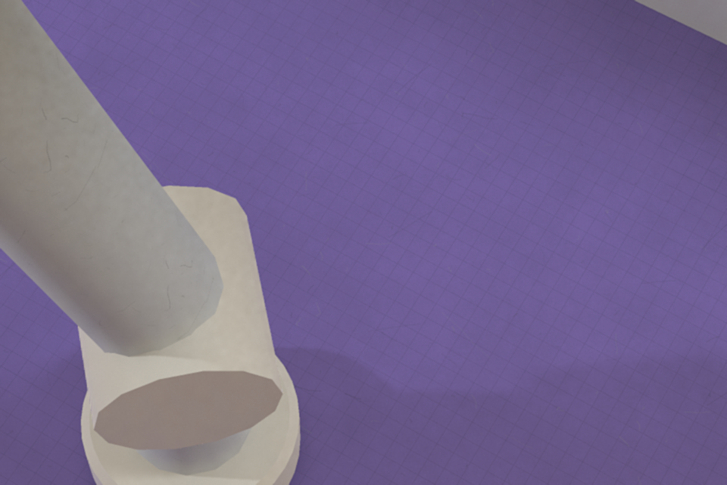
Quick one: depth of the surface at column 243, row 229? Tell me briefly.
75.3cm, roughly.
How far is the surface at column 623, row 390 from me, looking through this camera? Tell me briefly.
Looks like 88.3cm.
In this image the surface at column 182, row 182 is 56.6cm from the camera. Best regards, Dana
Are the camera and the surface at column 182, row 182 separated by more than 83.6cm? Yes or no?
no
